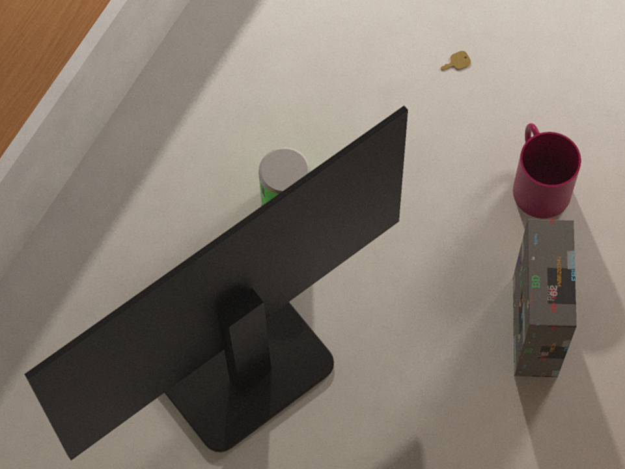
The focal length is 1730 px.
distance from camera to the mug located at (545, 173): 2.55 m.
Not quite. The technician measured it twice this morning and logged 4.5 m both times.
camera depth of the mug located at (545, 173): 4.5 m.
